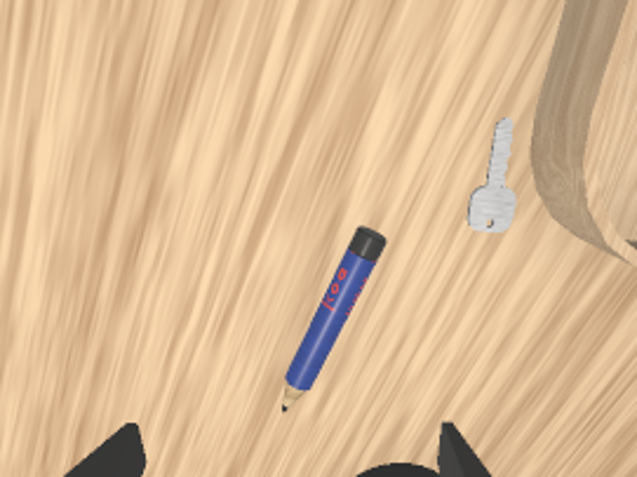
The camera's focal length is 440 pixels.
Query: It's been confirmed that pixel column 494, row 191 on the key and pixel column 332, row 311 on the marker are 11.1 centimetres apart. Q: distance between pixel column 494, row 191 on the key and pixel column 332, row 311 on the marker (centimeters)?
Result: From pixel column 494, row 191 on the key to pixel column 332, row 311 on the marker it is 11.1 centimetres.
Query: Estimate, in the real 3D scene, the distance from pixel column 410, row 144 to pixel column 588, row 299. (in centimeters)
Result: Taking depth into account, pixel column 410, row 144 and pixel column 588, row 299 are 14.7 centimetres apart.
